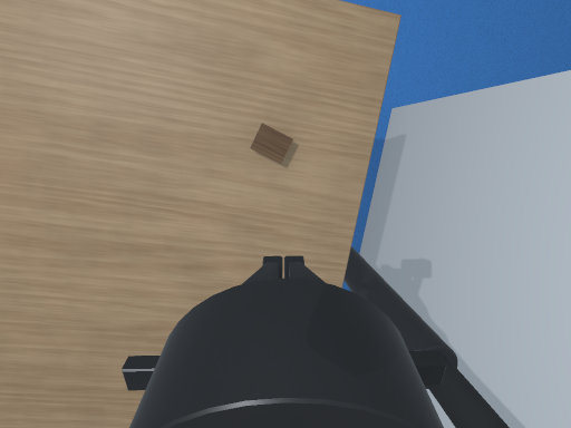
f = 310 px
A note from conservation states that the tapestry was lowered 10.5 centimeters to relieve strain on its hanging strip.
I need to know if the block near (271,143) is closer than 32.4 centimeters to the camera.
Nope.
